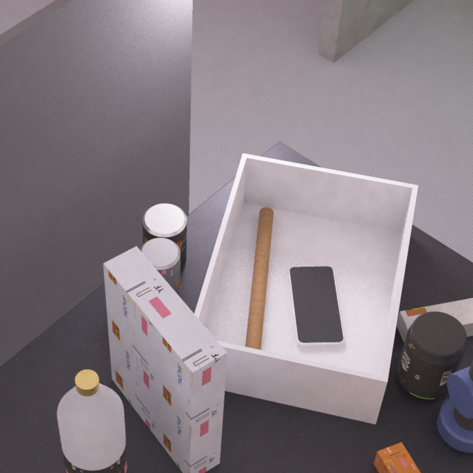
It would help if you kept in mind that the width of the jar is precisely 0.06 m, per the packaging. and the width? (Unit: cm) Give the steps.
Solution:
Actual span = 6.0 cm, as given
So the width is 6.0 cm.
